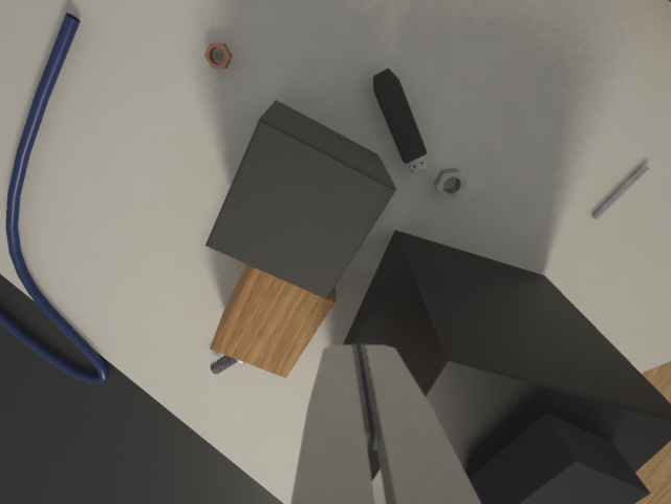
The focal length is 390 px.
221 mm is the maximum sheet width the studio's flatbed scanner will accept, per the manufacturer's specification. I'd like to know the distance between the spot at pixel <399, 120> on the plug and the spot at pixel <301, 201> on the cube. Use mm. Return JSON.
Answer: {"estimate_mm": 66}
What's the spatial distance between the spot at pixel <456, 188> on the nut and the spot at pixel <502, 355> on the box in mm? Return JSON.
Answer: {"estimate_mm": 89}
